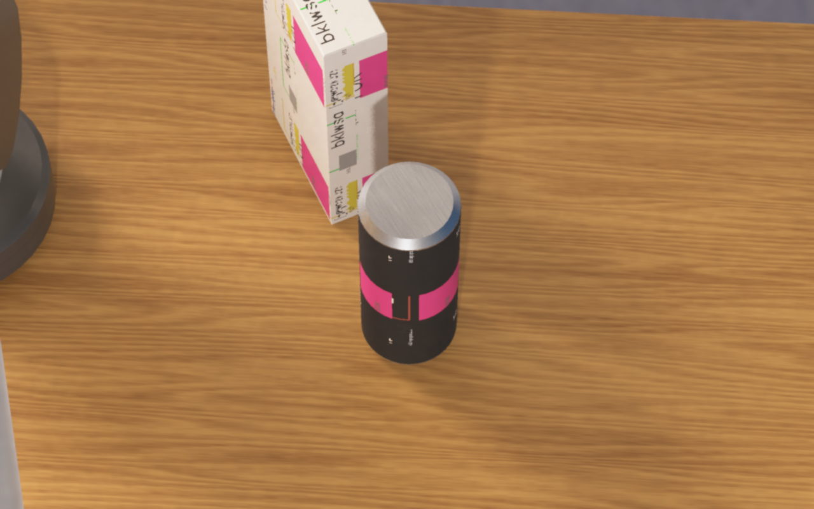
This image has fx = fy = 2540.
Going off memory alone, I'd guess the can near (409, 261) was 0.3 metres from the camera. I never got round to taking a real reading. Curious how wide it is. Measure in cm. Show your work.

Depth ≈ 133.0 cm
Endpoints: (359, 263), (458, 263)
Size in pixels = 458 - 359 = 99 px
True size = depth · size in pixels / focal length = 133.0 · 99 / 2540 = 5.2 cm
